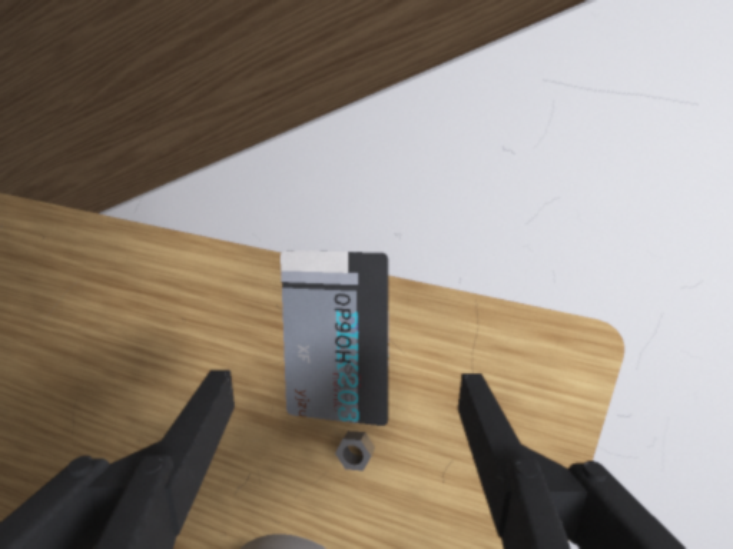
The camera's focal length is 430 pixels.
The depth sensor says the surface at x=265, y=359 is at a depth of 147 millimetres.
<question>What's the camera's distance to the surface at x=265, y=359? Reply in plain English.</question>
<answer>The camera is 147 millimetres from the surface at x=265, y=359.</answer>
